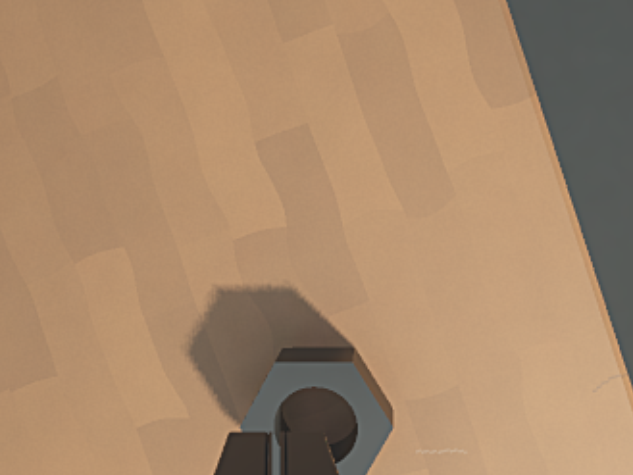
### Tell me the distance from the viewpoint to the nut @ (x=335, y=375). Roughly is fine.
21 cm

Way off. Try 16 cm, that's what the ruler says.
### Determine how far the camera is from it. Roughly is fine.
16 cm

